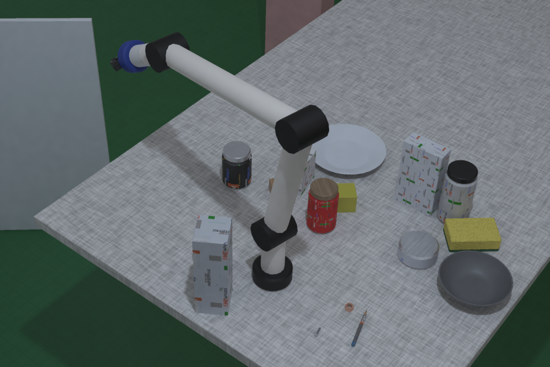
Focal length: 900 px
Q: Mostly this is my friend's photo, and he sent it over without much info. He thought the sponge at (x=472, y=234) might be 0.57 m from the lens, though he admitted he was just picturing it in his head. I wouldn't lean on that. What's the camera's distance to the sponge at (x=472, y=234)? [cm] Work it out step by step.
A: Real size ≈ 11.5 cm
Edges: (444, 235), (499, 234)
Apparent size = √((499 − 444)² + (235 − 234)²) = 55 px
Distance from the camera = focal length × real size ÷ apparent size = 900 × 11.5 ÷ 55 = 188.2 cm
